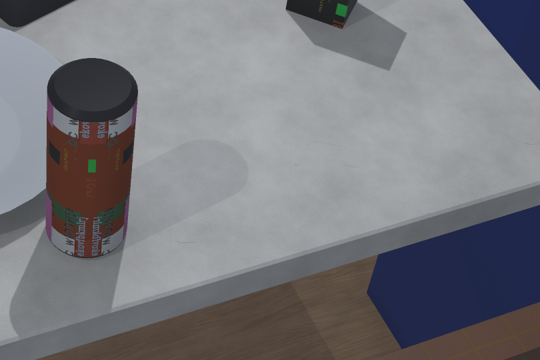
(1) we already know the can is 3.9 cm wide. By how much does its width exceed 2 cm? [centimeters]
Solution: 1.9 cm.
